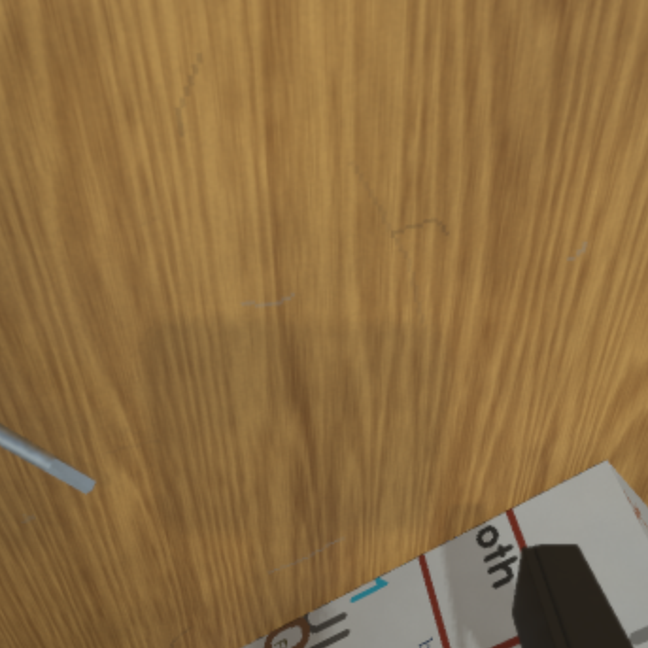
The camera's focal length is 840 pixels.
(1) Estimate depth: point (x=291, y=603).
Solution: 212 mm
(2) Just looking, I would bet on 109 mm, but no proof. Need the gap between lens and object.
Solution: 212 mm
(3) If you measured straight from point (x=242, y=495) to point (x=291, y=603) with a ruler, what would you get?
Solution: 48 mm
